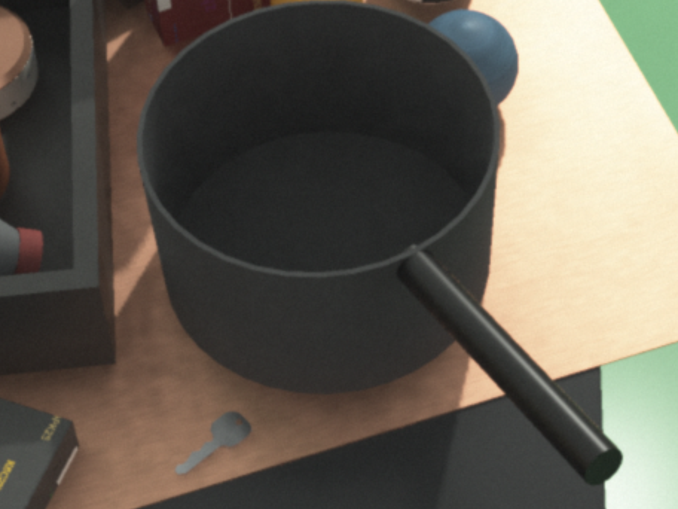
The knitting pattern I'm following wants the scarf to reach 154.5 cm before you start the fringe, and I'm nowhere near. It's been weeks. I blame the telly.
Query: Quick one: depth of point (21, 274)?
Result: It's about 107.7 cm away.
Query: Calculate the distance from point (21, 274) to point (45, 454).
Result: Around 9.9 cm, point to point.
